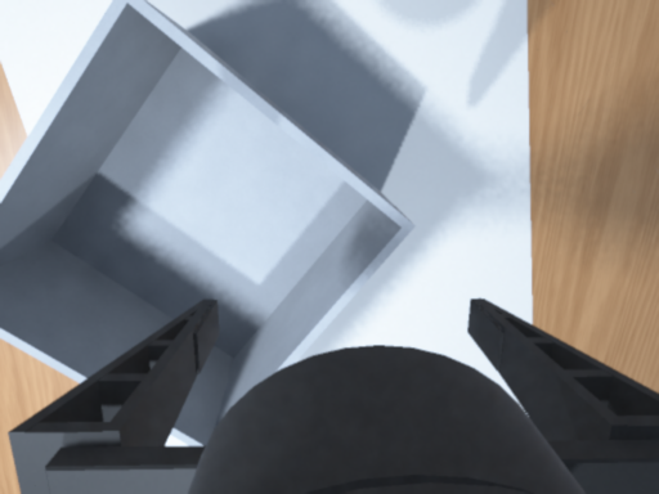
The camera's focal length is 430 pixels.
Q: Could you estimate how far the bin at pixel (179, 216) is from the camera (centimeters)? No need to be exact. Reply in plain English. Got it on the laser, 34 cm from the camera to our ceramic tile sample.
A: The bin at pixel (179, 216) sits about 26 cm away.
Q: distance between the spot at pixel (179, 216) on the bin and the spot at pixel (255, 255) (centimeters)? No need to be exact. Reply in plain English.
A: roughly 5 cm
